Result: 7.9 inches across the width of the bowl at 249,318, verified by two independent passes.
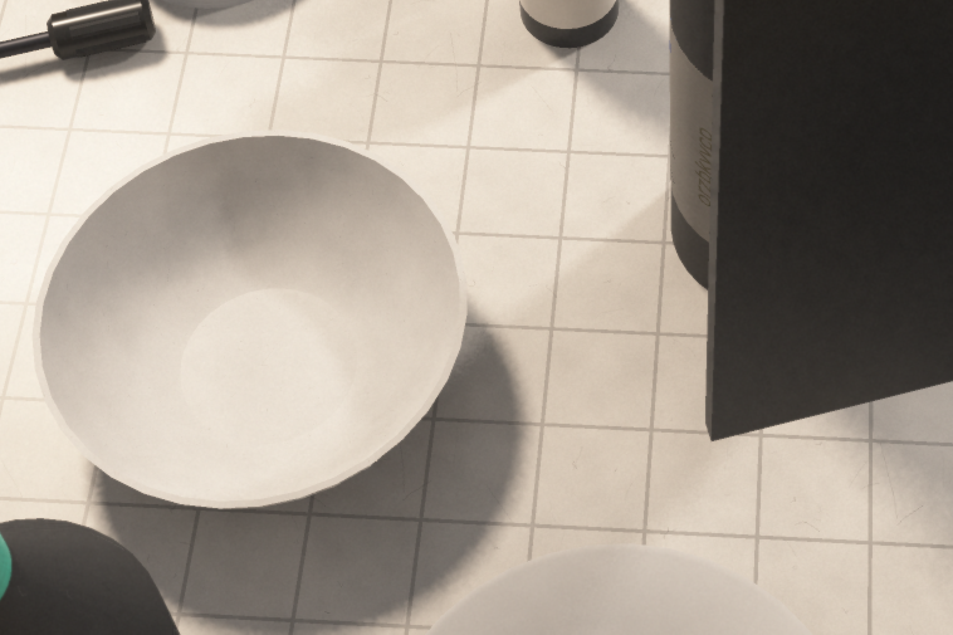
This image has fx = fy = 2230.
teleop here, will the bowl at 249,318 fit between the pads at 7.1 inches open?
No.
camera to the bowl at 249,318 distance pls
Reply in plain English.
It's 43.2 inches away.
